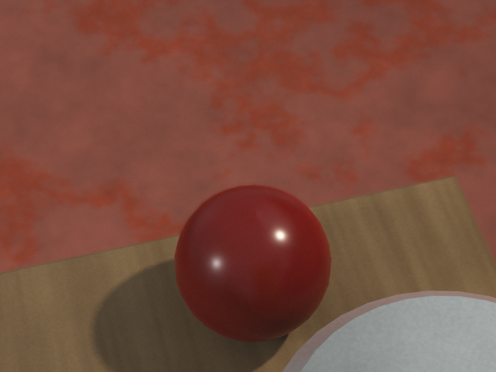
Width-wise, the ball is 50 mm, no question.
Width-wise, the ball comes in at 50 mm.
